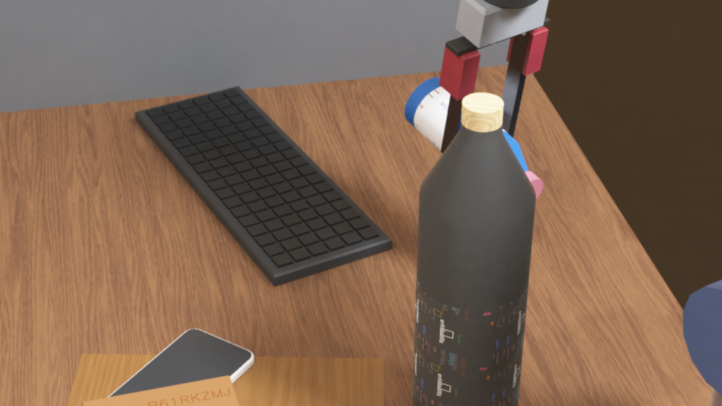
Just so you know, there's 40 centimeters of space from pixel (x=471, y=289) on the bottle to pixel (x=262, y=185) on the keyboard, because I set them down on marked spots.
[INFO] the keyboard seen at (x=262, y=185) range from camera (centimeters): 131
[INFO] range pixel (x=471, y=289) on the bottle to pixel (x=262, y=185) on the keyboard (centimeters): 40
